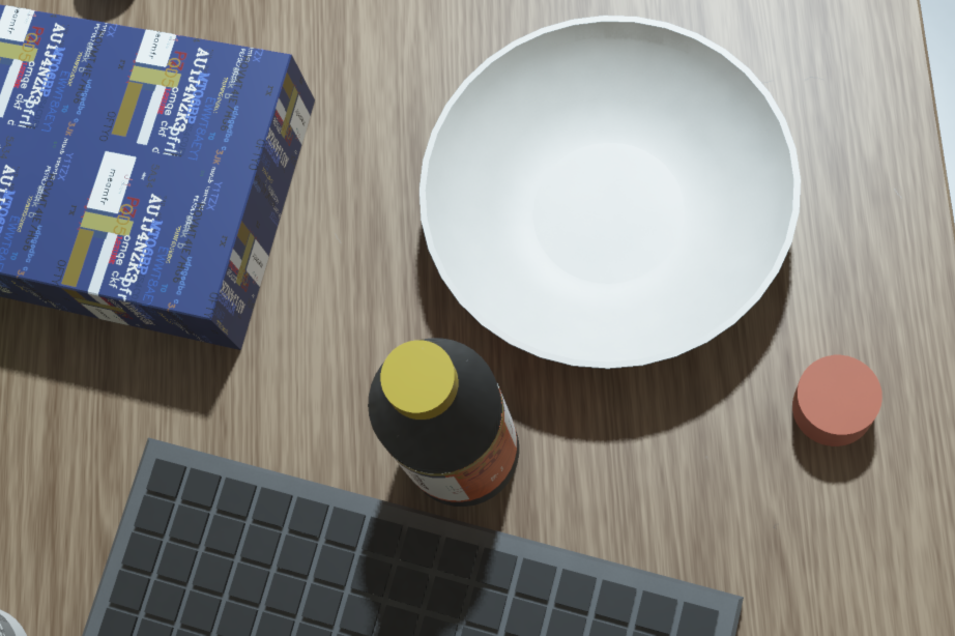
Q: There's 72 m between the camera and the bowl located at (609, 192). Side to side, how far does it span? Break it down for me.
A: 72 m can't be right, so I'll go by the picture.
Distance ≈ 72.5 cm
Edges: (420, 191), (799, 191)
Size in the image = 799 − 420 = 379 px
Focal length ≈ 1490 px
Physical size = distance × size in the image ÷ focal length = 72.5 × 379 ÷ 1490 = 18.4 cm
